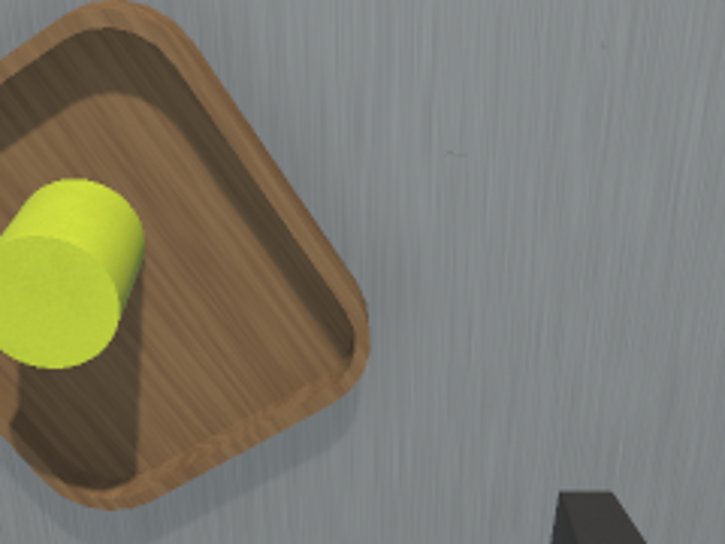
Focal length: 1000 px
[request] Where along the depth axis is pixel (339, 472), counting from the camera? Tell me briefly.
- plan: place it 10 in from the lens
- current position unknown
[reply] Roughly 10.3 in.
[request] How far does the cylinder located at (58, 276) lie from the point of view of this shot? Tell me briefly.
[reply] It's roughly 7.7 in from the lens.
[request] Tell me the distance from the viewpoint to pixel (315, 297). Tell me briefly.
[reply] Pixel (315, 297) sits about 9.4 in away.
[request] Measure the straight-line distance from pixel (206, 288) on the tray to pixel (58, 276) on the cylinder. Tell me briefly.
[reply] Looks like 1.8 in.
